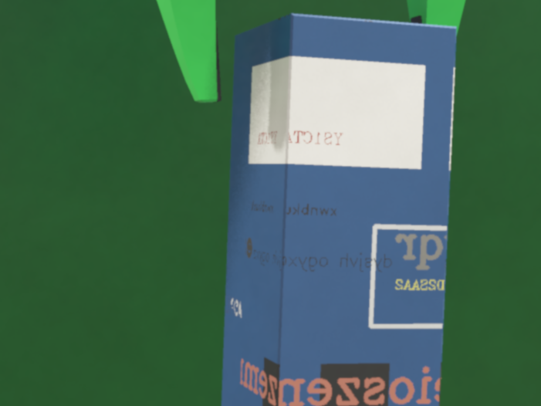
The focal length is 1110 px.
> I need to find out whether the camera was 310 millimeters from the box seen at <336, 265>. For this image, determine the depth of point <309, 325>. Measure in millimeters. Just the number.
425
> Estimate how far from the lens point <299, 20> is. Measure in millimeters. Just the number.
420
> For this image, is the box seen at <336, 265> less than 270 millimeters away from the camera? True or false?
false
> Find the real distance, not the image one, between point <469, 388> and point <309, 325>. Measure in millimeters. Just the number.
457
